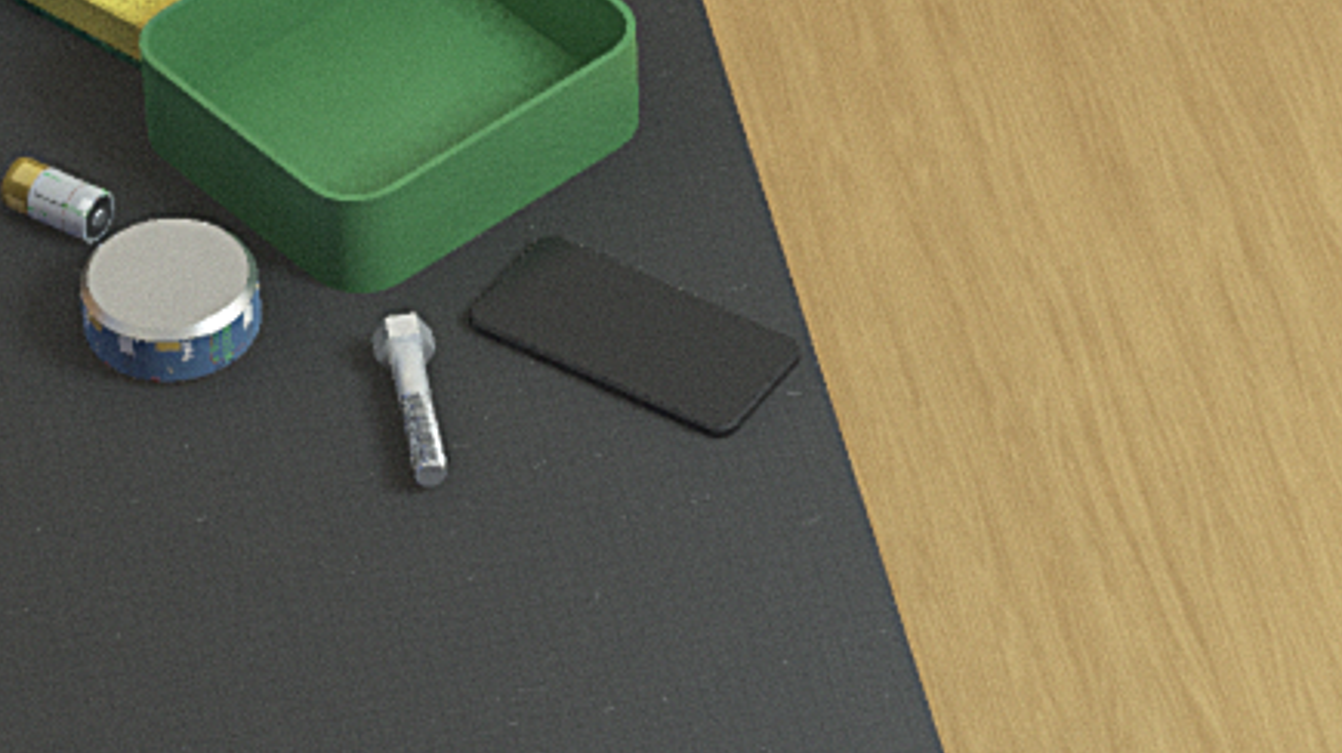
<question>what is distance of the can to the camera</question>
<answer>3.36 m.</answer>
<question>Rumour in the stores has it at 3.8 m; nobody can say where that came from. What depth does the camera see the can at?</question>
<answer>3.36 m.</answer>
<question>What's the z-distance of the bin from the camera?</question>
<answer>3.52 m.</answer>
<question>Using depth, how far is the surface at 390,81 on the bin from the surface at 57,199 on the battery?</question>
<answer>0.19 m.</answer>
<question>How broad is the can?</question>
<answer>0.08 m.</answer>
